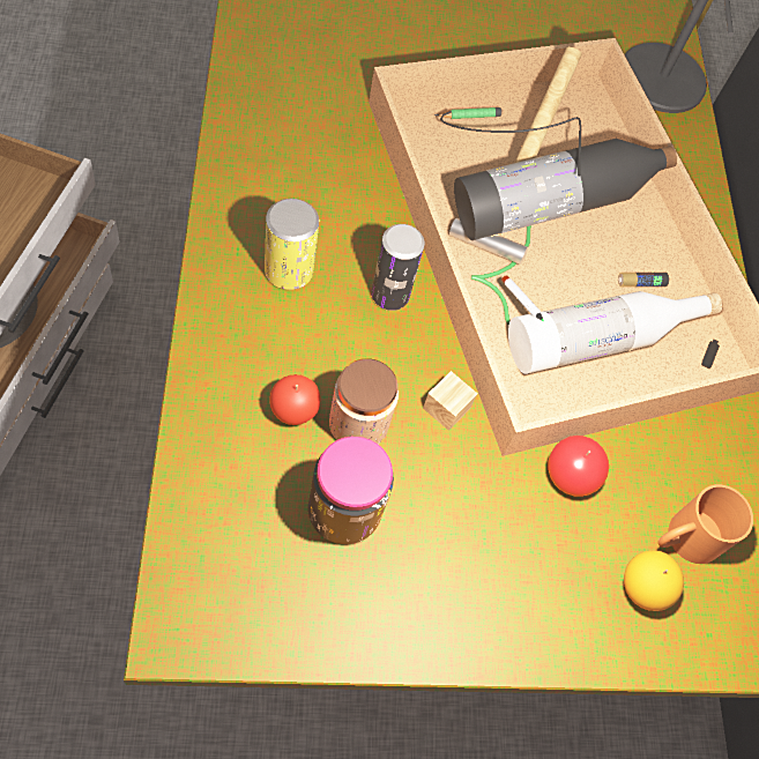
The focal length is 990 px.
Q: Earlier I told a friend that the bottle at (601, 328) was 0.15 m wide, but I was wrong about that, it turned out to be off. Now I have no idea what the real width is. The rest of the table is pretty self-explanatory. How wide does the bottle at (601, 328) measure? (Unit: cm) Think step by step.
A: Distance from the camera ≈ 130.4 cm
Endpoints: (609, 297), (621, 351)
Span in the image = sqrt((621 - 609)^2 + (351 - 297)^2) = 55 px
Real span = distance from the camera * span in the image / focal length = 130.4 * 55 / 990 = 7.2 cm
